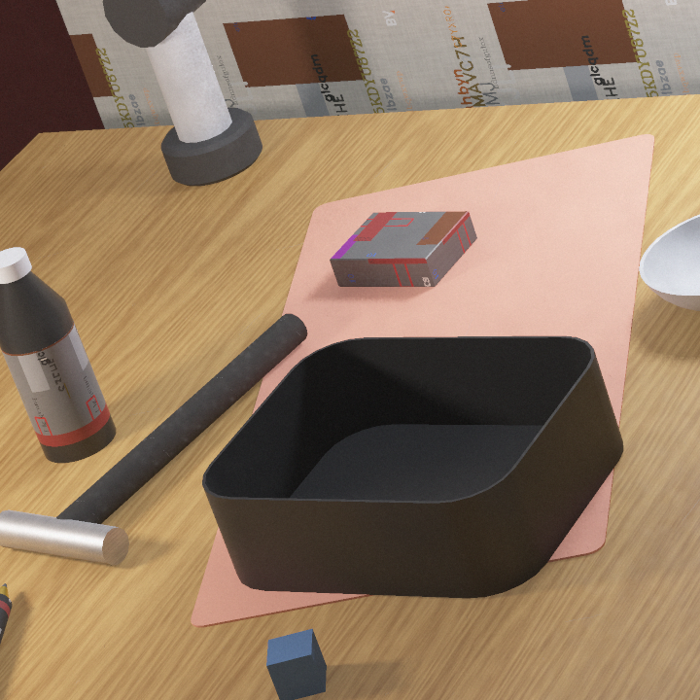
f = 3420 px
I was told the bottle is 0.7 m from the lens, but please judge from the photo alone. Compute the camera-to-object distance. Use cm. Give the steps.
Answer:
Physical size ≈ 16.9 cm
Edge pixels: (3, 251), (87, 457)
Size in pixels = √((87 − 3)² + (457 − 251)²) = 222 px
Distance from the camera = focal length × physical size / size in pixels = 3420 × 16.9 / 222 = 260.4 cm
